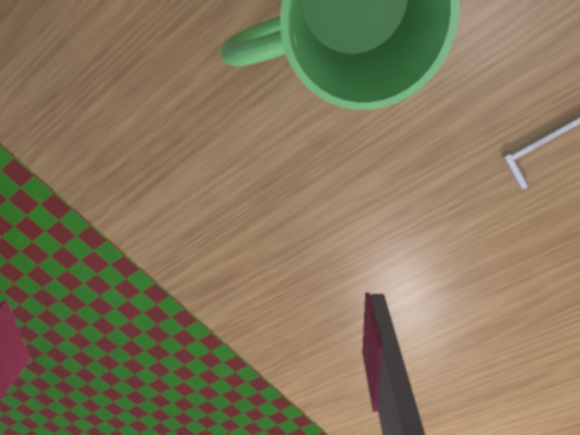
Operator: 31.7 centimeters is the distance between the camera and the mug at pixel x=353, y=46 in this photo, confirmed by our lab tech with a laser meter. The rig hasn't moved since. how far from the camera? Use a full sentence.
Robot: The distance from the camera to the mug at pixel x=353, y=46 is 31.7 centimeters.
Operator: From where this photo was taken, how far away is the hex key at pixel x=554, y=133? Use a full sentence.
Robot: The hex key at pixel x=554, y=133 has a depth from the camera of 33.6 centimeters.
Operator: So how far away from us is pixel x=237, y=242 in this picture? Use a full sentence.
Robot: The distance from the camera to pixel x=237, y=242 is 42.2 centimeters.
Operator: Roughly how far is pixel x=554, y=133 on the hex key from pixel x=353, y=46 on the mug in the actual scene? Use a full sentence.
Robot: The direct distance between pixel x=554, y=133 on the hex key and pixel x=353, y=46 on the mug works out to 17.1 centimeters.
